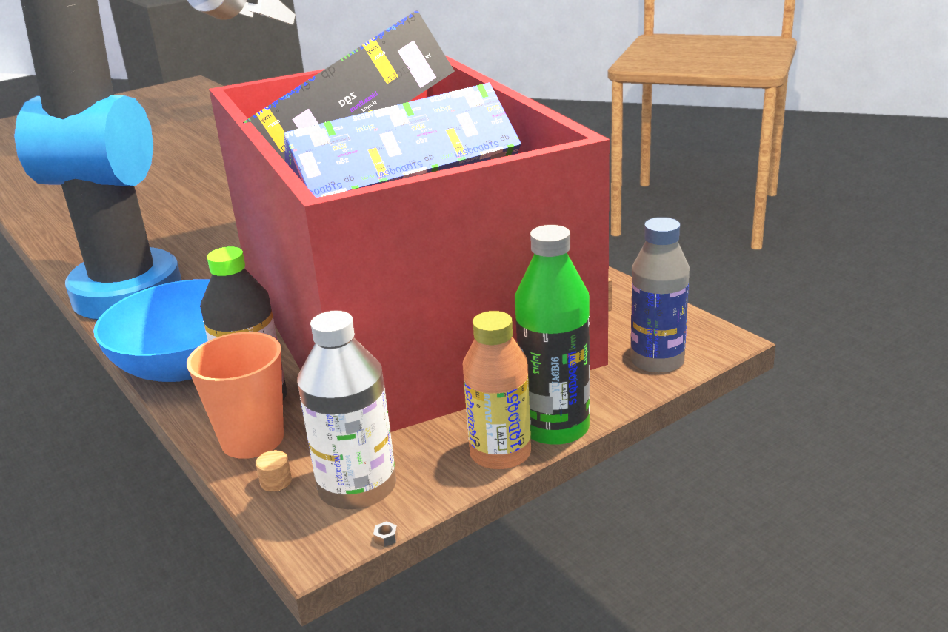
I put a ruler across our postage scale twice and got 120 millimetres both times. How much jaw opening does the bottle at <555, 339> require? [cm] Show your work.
Depth ≈ 75.3 cm
Endpoints: (516, 336), (589, 333)
Apparent size = √((589 - 516)² + (336 - 333)²) = 73 px
Focal length ≈ 950 px
True size = depth × apparent size / focal length = 75.3 × 73 / 950 = 5.8 cm
